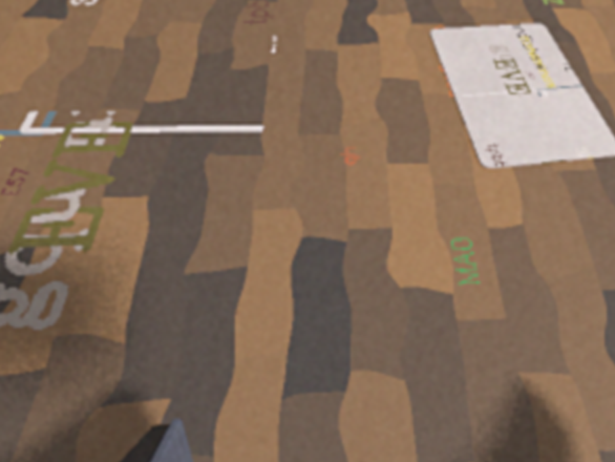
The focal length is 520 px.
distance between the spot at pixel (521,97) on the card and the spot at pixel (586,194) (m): 0.052
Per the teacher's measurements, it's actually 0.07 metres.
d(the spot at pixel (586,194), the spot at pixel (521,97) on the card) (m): 0.07
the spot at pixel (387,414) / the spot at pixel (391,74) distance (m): 0.185
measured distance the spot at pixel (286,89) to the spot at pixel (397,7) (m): 0.104
